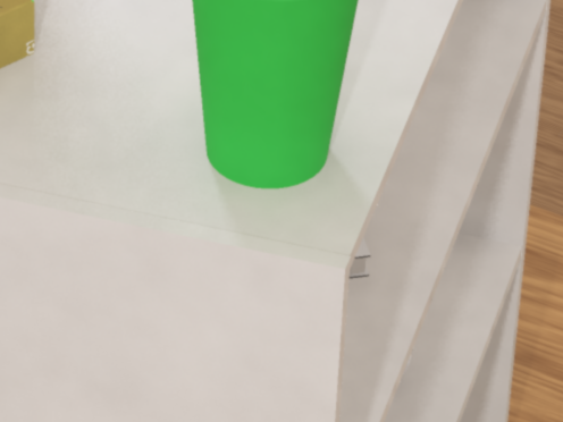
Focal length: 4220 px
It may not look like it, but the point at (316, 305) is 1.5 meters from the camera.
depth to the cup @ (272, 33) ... 1.5 meters
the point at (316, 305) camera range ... 1.5 meters
